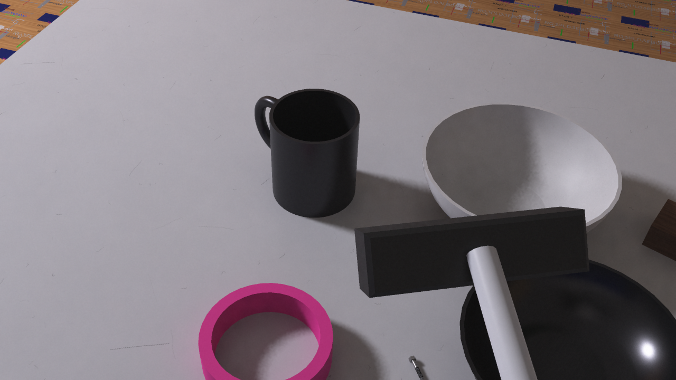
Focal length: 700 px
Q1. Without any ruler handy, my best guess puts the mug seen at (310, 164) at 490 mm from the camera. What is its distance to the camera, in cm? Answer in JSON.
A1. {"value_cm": 56.7}

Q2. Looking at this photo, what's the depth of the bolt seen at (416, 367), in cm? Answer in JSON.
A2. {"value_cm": 50}

